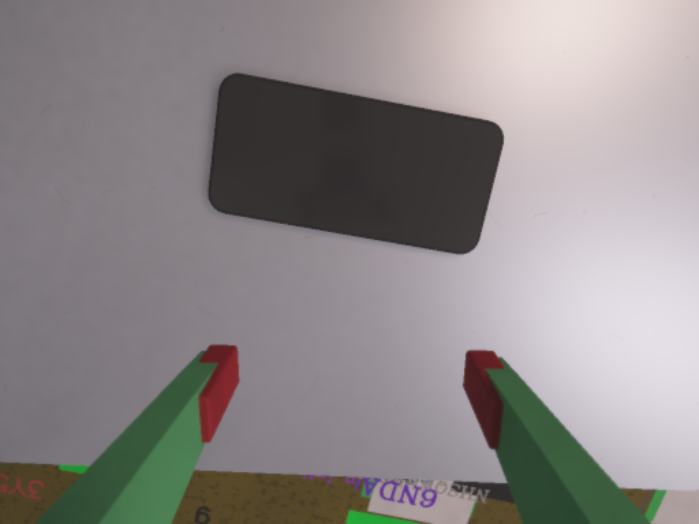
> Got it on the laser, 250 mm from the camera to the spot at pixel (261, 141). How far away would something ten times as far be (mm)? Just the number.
2500
